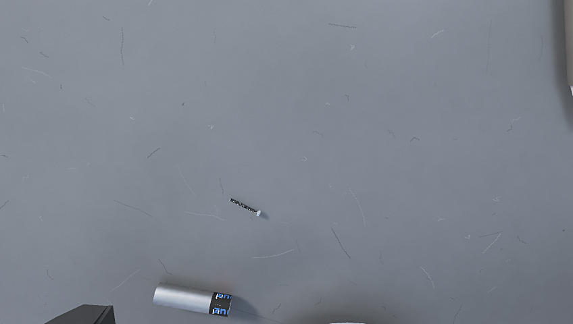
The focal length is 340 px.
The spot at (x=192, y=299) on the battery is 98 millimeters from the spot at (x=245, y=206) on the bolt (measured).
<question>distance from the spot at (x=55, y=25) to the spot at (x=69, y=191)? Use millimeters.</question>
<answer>126 millimeters</answer>
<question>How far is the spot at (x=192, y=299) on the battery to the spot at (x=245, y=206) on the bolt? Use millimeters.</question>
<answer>98 millimeters</answer>
